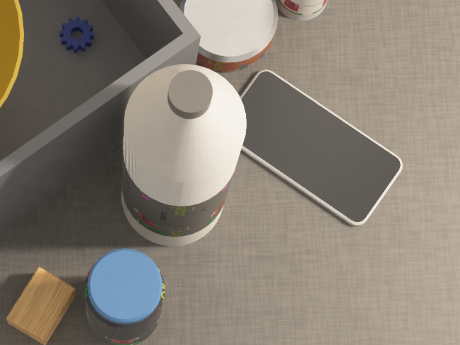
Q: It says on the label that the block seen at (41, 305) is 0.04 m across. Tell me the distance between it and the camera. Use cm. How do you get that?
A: Physical span = 4.0 cm (from the question)
Endpoints: (22, 293), (61, 318)
Span in the image = sqrt((61 - 22)**2 + (318 - 293)**2) = 46 px
Focal length ~ 1650 px
Depth = focal length * physical span / span in the image = 1650 * 4.0 / 46 = 143.5 cm
